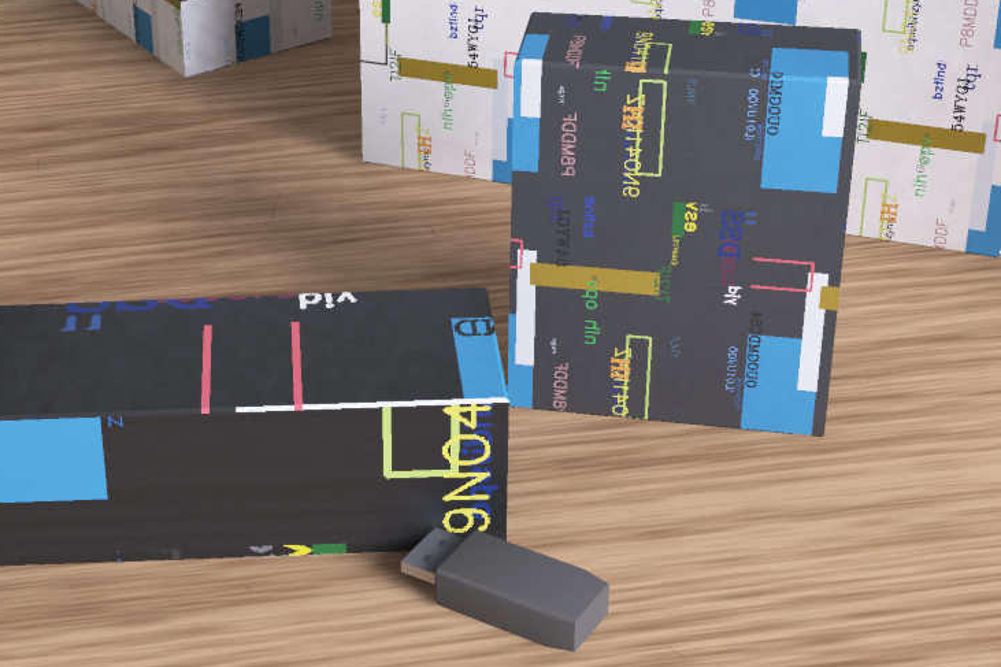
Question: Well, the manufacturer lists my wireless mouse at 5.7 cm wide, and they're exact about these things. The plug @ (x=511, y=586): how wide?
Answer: 1.8 cm.

